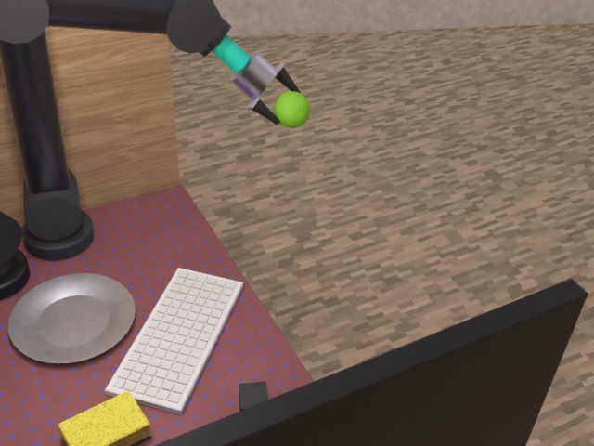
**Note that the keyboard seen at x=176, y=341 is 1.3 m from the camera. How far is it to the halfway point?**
0.65 m

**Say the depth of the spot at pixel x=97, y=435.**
1.122 m

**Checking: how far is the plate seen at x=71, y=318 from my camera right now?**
1.35 m

